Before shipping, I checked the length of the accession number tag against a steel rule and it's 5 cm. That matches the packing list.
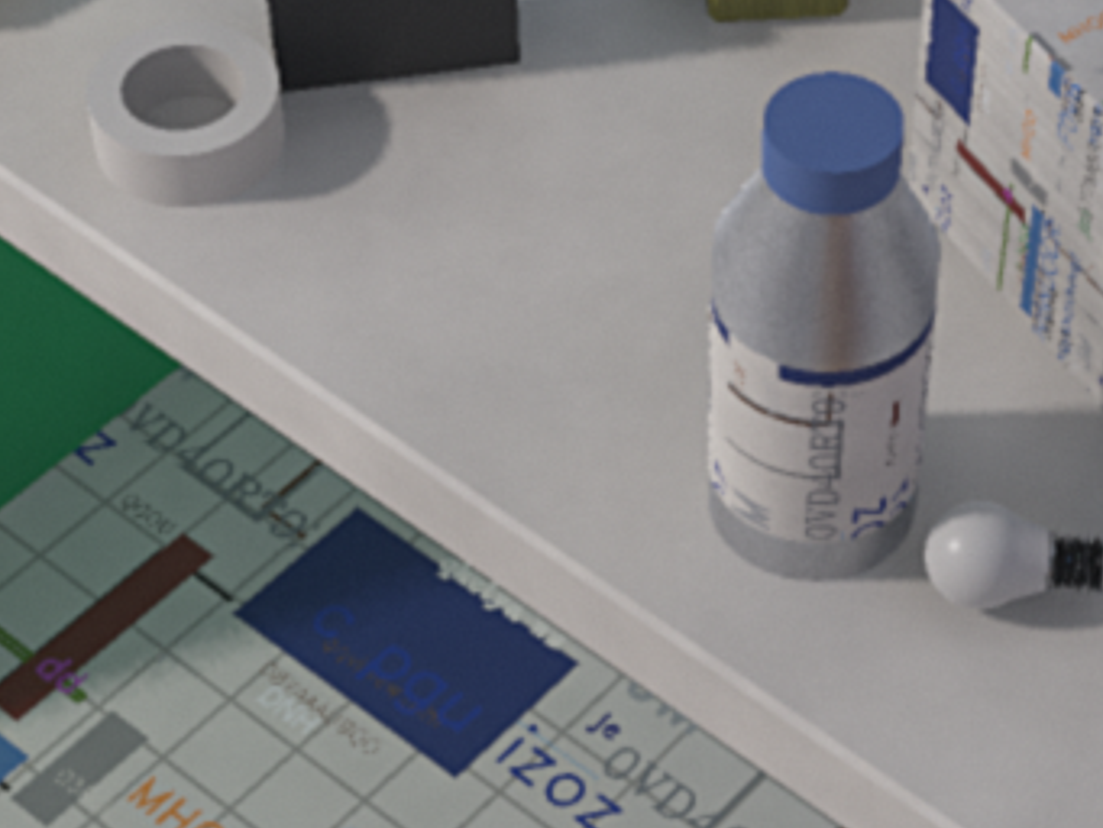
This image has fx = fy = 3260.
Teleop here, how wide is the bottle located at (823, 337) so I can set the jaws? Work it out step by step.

Distance from the camera ≈ 71.8 cm
Edge pixels: (714, 323), (933, 329)
Apparent span = √((933 - 714)² + (329 - 323)²) = 219 px
Real span = distance from the camera · apparent span / focal length = 71.8 · 219 / 3260 = 4.8 cm
